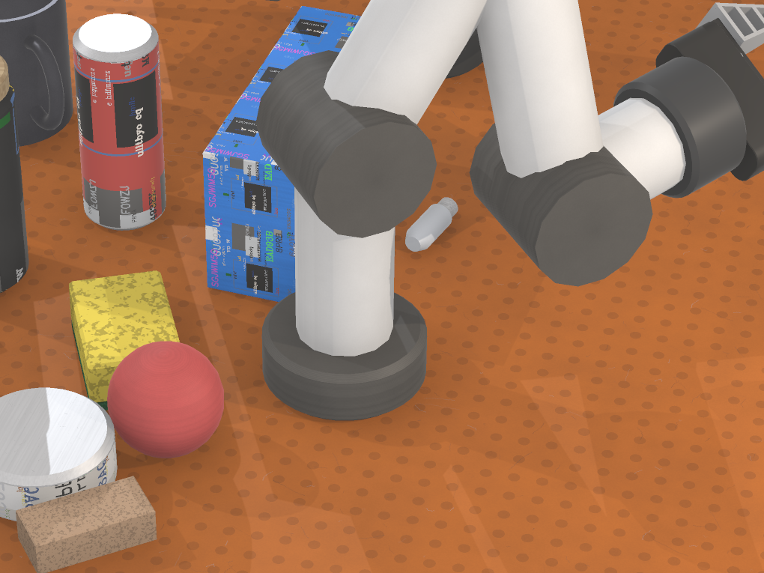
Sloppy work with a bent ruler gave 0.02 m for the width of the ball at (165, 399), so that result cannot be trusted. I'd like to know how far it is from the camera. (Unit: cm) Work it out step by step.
True size ≈ 6.5 cm
Edges: (107, 399), (223, 399)
Size in the image = 223 − 107 = 116 px
Focal length ≈ 2670 px
Depth = focal length × true size ÷ size in the image = 2670 × 6.5 ÷ 116 = 149.6 cm
